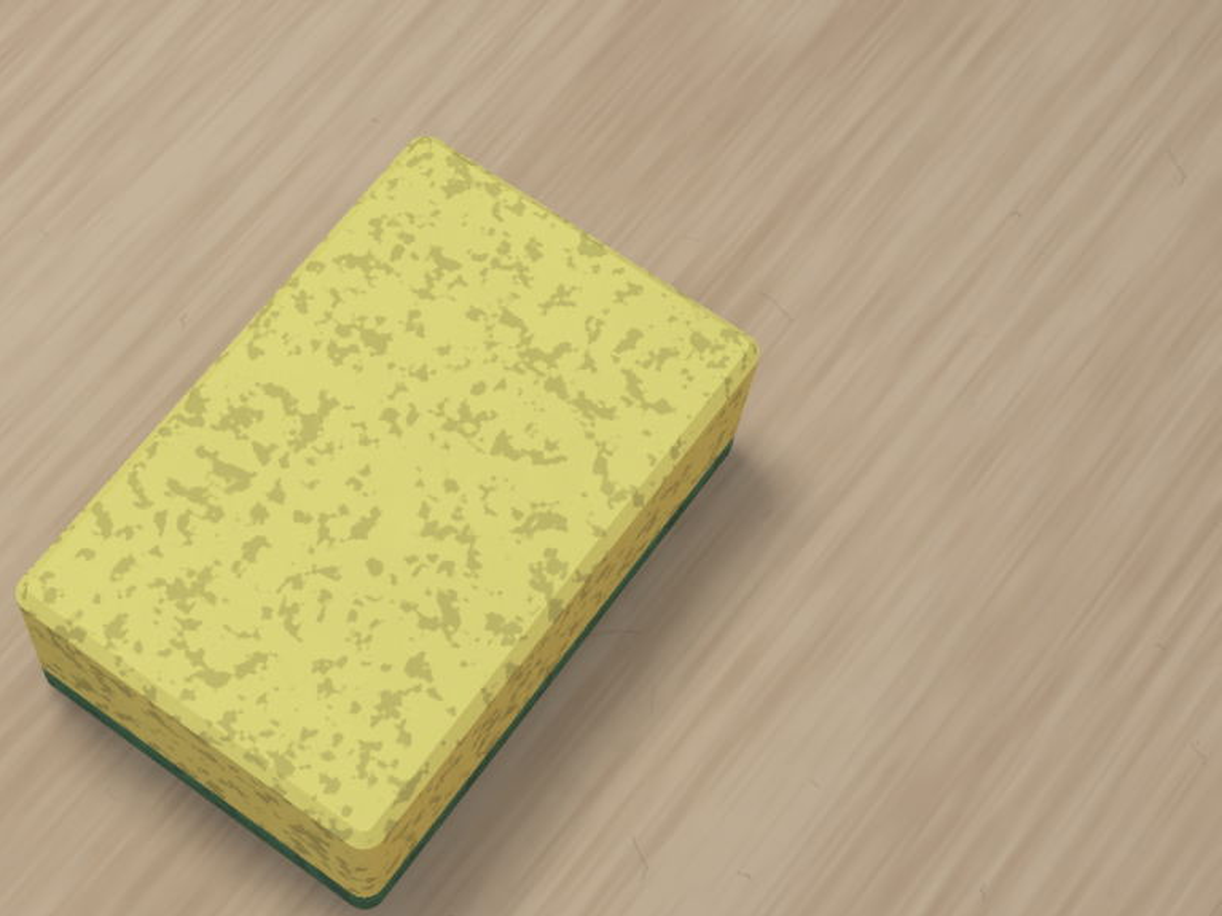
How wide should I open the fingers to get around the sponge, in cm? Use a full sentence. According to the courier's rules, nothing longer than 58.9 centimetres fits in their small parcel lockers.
The sponge measures 7.2 centimetres across.
